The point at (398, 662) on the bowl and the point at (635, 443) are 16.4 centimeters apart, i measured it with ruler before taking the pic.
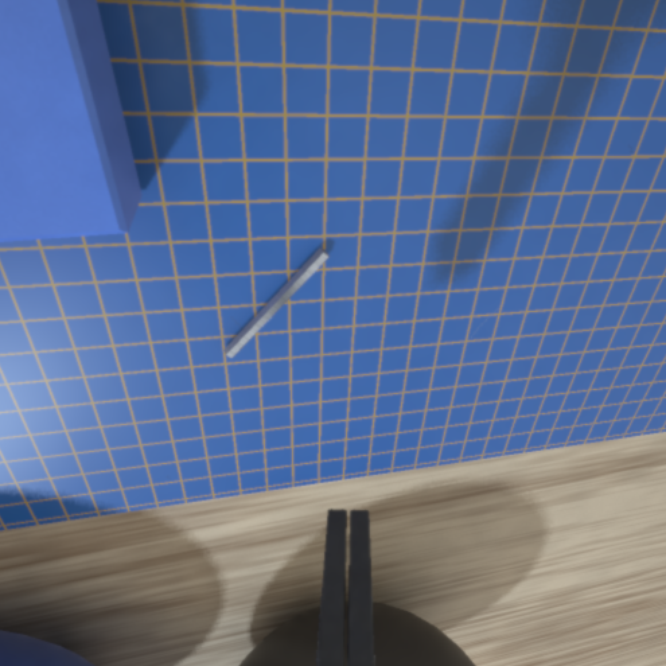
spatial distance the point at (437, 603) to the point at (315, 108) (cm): 30.3
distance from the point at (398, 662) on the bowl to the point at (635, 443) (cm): 16.4
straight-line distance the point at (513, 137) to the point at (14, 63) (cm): 12.4
